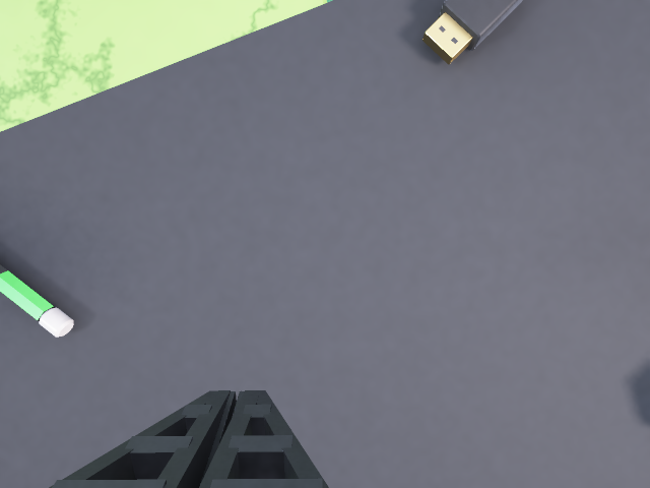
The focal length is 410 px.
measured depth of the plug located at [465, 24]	153mm.
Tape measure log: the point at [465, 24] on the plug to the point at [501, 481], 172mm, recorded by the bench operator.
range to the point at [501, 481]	155mm.
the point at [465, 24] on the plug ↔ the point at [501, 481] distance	172mm.
